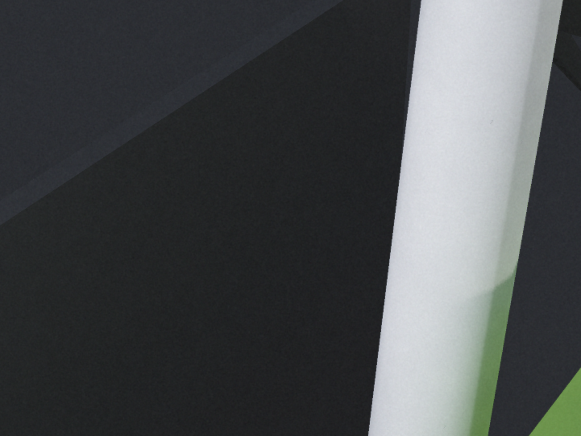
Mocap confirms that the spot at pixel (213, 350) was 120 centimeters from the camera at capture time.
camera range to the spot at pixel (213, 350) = 120 centimeters.
